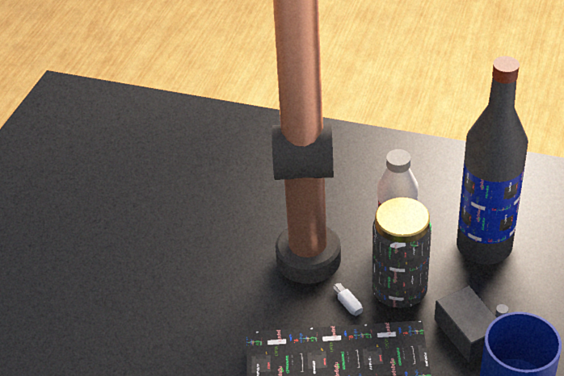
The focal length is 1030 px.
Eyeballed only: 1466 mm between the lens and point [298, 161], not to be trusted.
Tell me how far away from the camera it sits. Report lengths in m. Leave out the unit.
1.211
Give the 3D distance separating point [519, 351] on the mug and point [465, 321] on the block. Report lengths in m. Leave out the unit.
0.074
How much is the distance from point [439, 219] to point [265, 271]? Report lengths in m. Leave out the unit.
0.254
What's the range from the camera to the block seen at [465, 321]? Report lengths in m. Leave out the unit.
1.237
